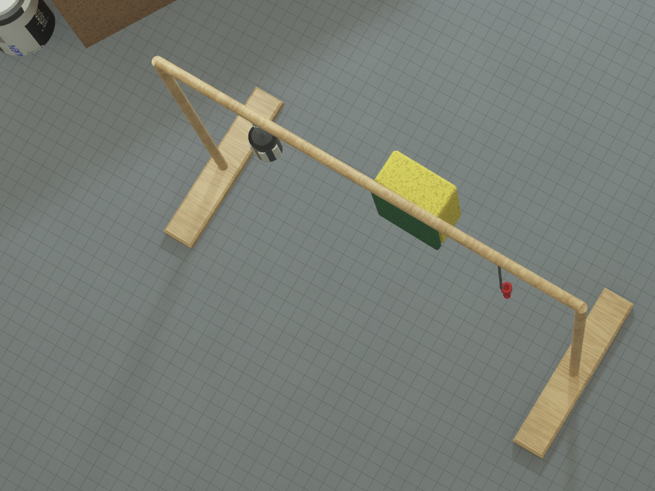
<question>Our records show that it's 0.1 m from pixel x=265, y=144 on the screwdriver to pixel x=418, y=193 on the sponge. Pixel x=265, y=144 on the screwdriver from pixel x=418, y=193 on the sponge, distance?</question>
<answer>0.1 m</answer>
